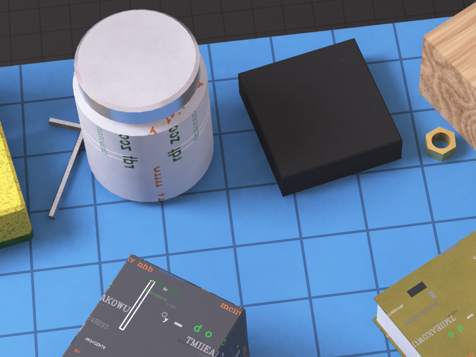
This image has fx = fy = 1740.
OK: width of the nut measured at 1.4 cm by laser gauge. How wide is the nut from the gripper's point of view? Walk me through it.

True span = 1.4 cm (given)
Answer: 1.4 cm
